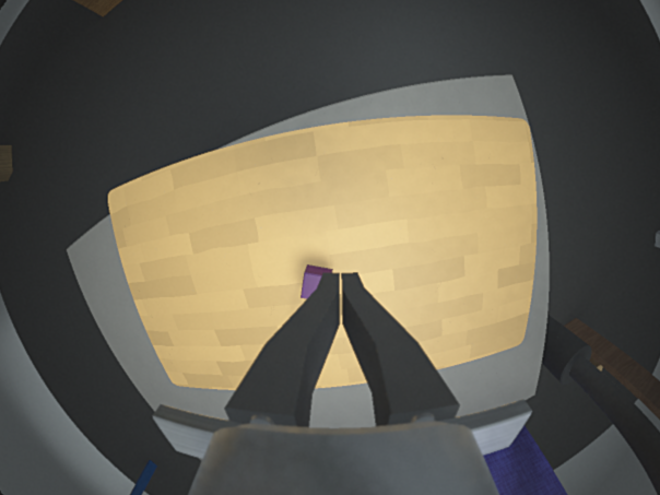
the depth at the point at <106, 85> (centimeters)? 84.3 centimetres
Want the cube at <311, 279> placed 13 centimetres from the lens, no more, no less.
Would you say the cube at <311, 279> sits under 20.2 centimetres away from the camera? no
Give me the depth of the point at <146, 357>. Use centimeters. 31.6 centimetres
